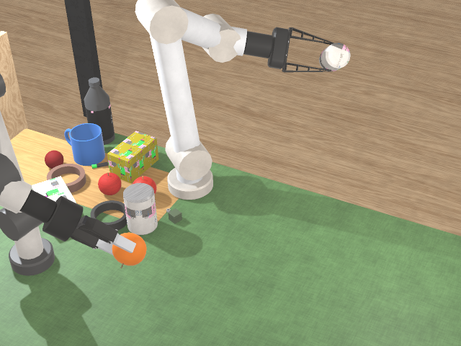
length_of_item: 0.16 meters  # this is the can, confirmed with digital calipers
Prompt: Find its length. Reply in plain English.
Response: The overall length of the can works out to 0.16 meters.

